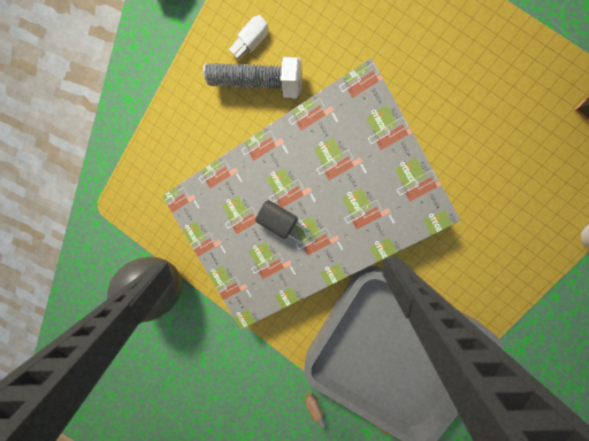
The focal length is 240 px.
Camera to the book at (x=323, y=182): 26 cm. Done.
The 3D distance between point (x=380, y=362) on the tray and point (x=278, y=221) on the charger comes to 23 cm.
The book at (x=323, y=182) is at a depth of 26 cm.
